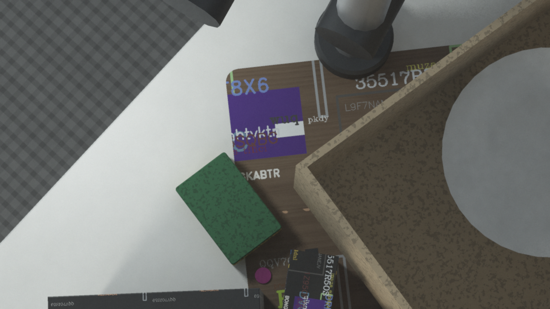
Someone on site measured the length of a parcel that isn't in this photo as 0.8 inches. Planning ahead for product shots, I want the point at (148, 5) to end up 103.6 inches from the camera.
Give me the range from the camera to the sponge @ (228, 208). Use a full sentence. Seen from the camera, the sponge @ (228, 208) lies at a depth of 56.3 inches.
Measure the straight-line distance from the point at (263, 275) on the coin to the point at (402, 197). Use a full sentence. Going straight from the point at (263, 275) on the coin to the point at (402, 197) covers 7.3 inches.
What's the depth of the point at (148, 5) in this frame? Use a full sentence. The camera sees the point at (148, 5) at a depth of 89.5 inches.
